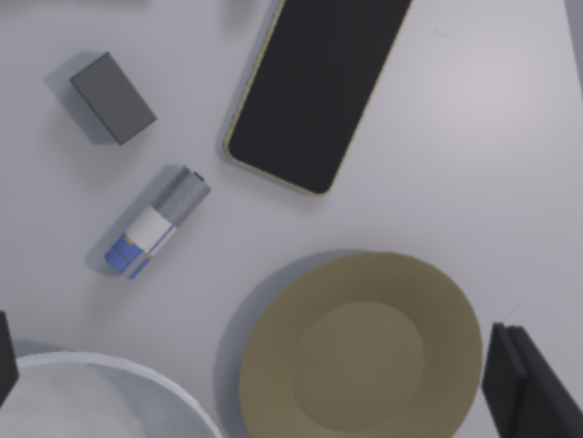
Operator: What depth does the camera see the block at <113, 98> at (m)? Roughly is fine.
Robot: 0.37 m
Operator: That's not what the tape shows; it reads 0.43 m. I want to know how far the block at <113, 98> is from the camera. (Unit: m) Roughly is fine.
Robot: 0.43 m
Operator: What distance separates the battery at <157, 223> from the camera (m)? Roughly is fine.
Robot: 0.45 m
